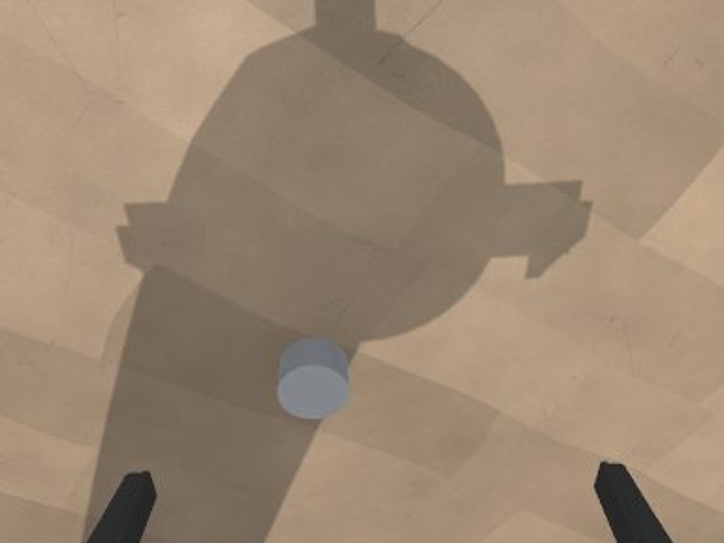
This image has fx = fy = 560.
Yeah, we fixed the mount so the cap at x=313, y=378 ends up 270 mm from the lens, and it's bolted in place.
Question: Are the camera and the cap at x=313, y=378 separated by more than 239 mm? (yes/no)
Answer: yes

